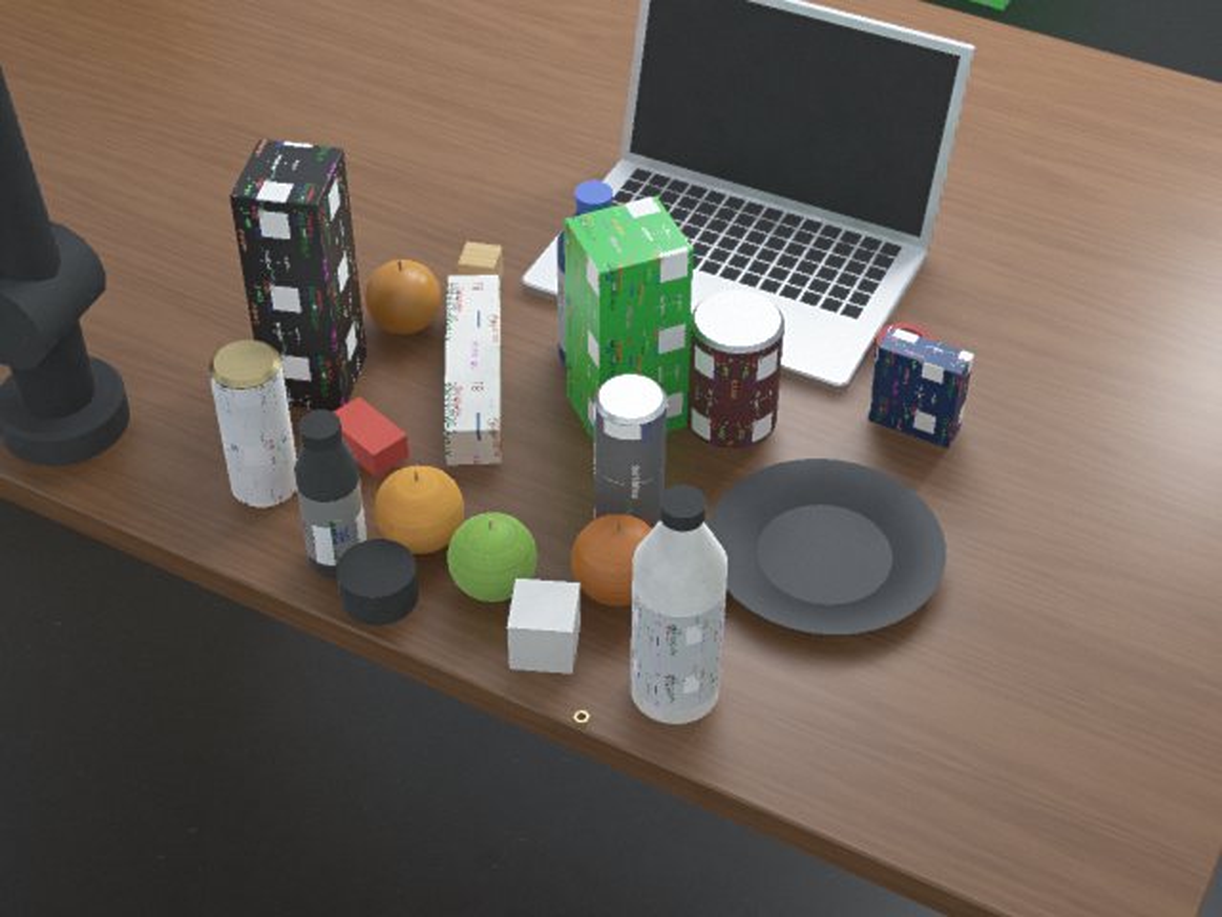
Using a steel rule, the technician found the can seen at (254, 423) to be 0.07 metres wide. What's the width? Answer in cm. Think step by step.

Real span ≈ 7.0 cm, as given
So the width is 7.0 cm.
